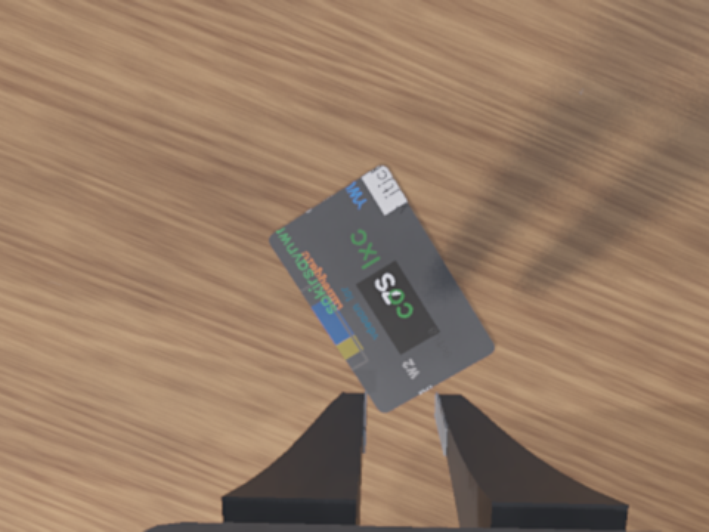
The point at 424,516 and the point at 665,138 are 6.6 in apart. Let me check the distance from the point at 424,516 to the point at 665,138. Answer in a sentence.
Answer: In the real scene, the point at 424,516 and the point at 665,138 are separated by 6.6 in, point to point.
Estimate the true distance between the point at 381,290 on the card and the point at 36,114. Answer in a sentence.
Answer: Measured in 3D, the distance from the point at 381,290 on the card to the point at 36,114 is 5.5 in.
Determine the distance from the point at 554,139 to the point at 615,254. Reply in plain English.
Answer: Straight-line distance, the point at 554,139 to the point at 615,254: 1.9 in.
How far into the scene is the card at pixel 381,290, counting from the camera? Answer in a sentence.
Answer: Along the camera's viewing axis, the card at pixel 381,290 is 7.3 in out.
